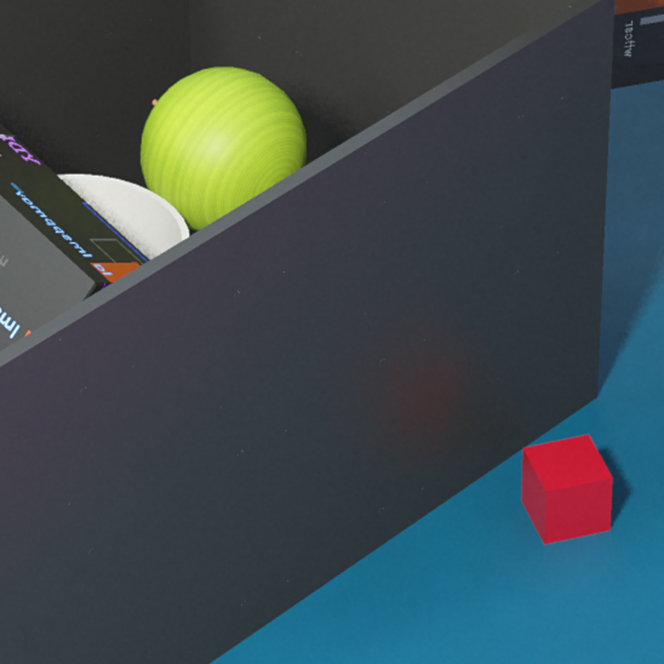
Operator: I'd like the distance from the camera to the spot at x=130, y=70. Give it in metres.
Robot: 2.01 m
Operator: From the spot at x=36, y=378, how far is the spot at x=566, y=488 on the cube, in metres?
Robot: 0.31 m
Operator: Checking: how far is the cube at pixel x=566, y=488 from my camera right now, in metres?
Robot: 1.85 m
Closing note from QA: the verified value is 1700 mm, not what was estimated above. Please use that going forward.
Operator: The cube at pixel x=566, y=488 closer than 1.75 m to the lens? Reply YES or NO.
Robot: YES
